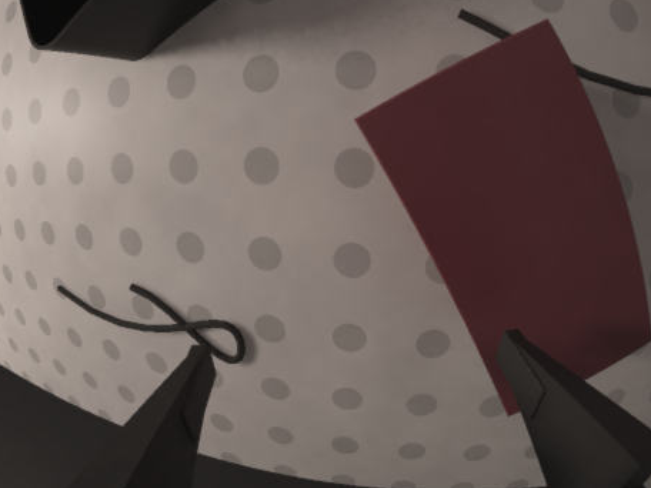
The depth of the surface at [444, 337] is 23.9 cm.
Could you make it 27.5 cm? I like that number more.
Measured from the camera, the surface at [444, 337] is 23.9 cm away.
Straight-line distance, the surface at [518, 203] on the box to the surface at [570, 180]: 2.1 cm.
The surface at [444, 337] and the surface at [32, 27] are 33.6 cm apart.
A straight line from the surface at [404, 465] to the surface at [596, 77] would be 34 cm long.
